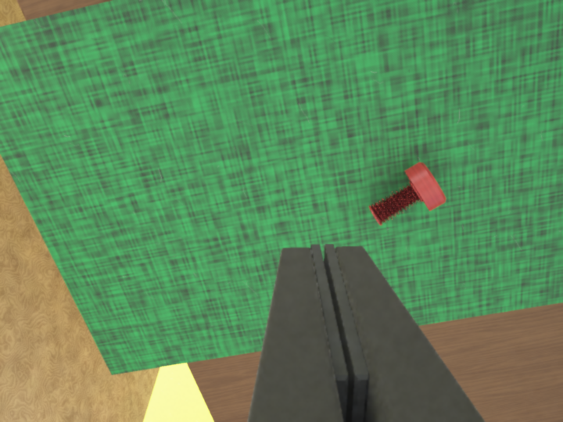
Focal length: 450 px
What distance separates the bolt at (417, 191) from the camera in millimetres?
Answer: Roughly 354 mm.
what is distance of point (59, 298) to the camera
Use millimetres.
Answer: Roughly 721 mm.
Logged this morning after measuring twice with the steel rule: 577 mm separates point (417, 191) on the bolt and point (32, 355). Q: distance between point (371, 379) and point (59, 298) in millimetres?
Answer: Roughly 765 mm.
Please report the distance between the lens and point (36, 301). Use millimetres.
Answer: Roughly 666 mm.
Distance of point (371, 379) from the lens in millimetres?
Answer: Roughly 60 mm.
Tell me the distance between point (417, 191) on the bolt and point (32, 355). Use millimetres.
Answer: 577 mm.
